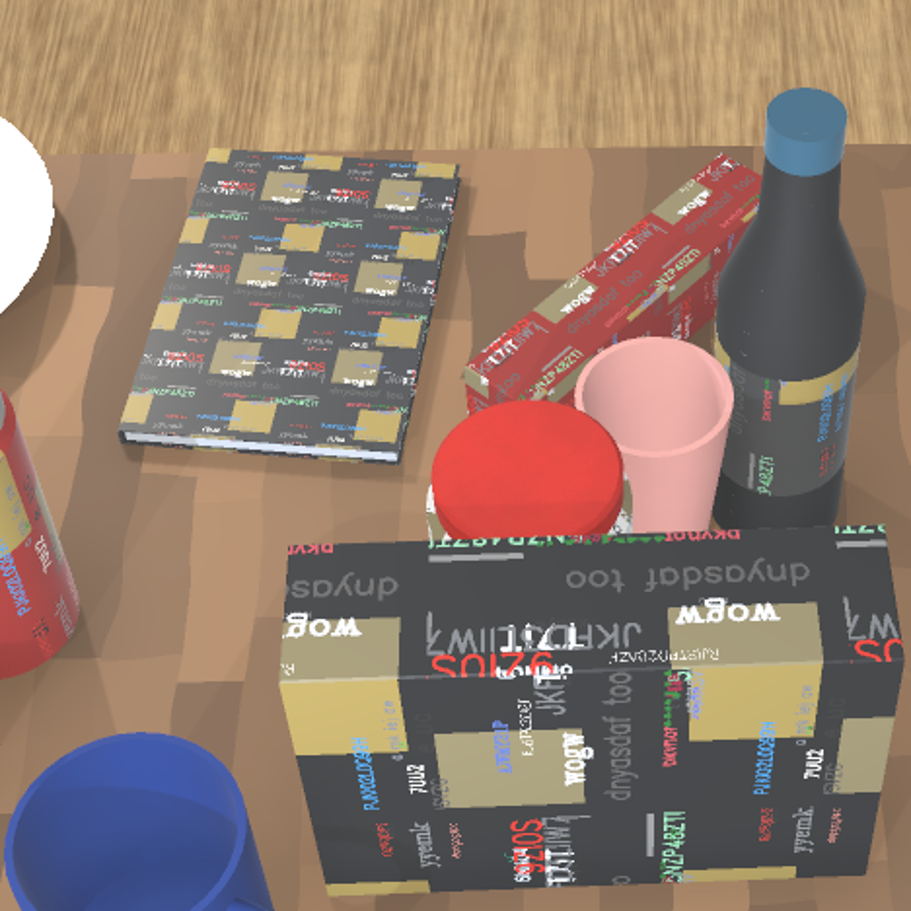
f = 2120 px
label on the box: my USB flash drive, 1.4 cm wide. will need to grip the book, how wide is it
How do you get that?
Distance ~ 103.1 cm
Opposite edges: (168, 278), (427, 333)
Apparent span = sqrt((427 - 168)**2 + (333 - 278)**2) = 265 px
True span = distance * apparent span / focal length = 103.1 * 265 / 2120 = 12.9 cm
